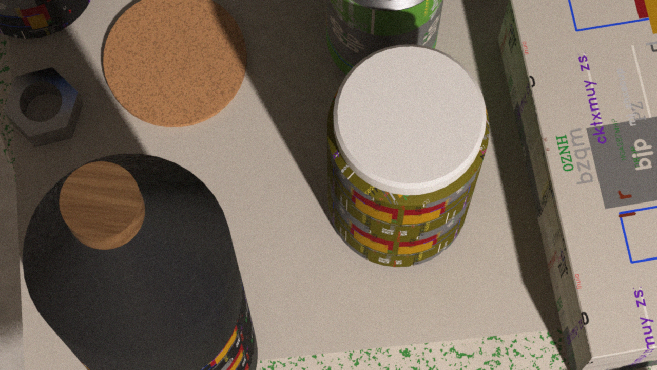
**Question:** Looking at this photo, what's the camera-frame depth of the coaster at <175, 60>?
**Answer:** 91.1 centimeters.

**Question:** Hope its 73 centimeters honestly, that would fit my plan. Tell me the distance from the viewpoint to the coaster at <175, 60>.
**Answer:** 91.1 centimeters.

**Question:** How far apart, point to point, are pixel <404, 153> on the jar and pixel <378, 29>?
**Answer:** 10.9 centimeters.

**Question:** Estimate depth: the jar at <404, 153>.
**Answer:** 73.8 centimeters.

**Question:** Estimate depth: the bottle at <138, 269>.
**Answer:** 59.4 centimeters.

